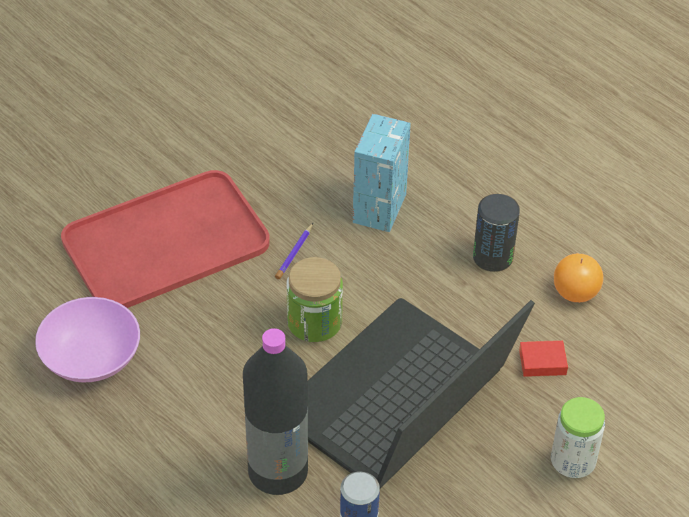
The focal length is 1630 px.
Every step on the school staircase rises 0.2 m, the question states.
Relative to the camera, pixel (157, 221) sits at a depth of 2.7 m.
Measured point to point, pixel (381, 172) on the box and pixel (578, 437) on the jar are 0.56 m apart.
